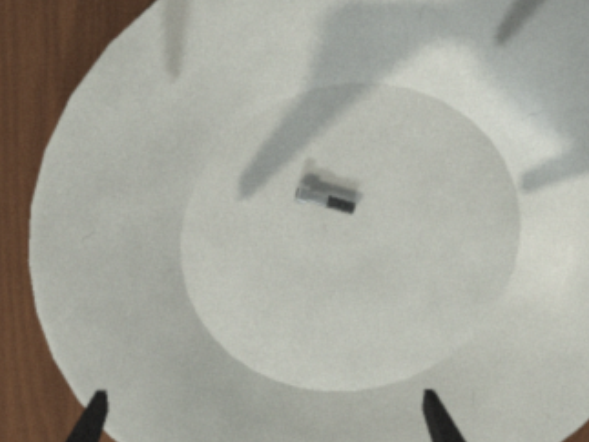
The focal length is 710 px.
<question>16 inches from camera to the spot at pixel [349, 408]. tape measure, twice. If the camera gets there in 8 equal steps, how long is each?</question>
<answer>2 inches</answer>
